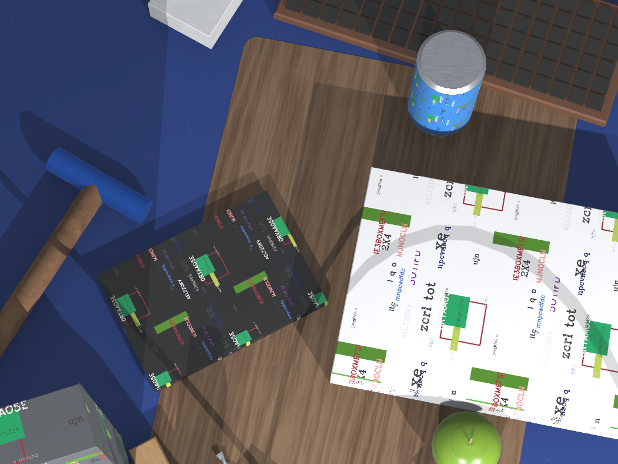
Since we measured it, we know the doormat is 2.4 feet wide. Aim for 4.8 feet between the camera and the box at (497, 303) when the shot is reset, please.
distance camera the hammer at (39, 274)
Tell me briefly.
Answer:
Depth: 4.7 feet.
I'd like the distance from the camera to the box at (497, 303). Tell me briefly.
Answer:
Roughly 4.5 feet from the viewpoint.
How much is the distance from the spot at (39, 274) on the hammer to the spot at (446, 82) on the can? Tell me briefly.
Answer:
Straight line: 1.4 feet.
